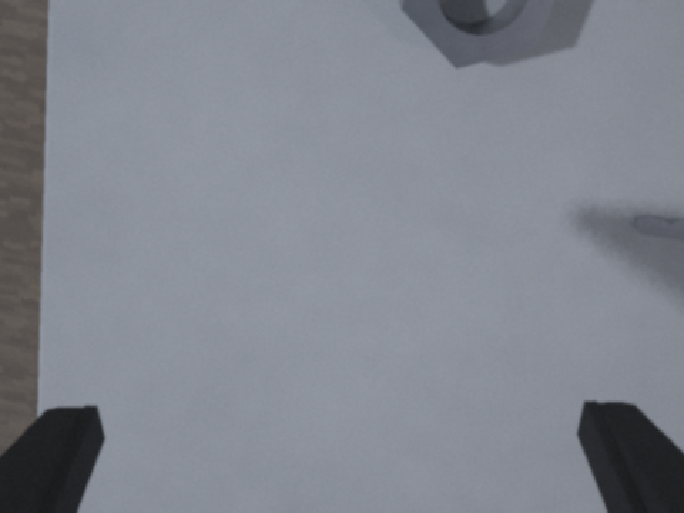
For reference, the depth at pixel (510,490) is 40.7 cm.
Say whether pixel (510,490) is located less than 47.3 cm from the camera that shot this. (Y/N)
Y.
